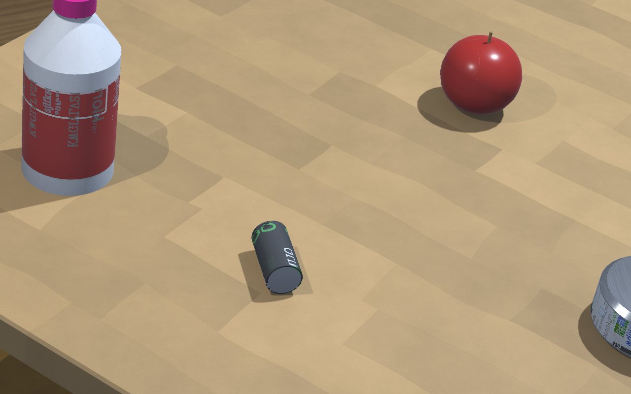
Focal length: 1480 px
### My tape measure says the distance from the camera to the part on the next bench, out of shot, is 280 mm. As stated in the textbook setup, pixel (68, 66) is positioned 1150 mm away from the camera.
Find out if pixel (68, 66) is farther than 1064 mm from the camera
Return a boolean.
true

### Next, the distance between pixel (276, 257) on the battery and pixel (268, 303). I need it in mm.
36 mm

